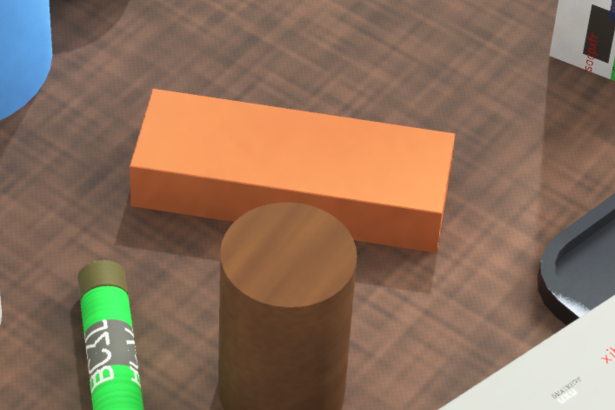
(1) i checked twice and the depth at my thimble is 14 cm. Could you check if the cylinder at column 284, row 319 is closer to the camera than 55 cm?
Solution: No.
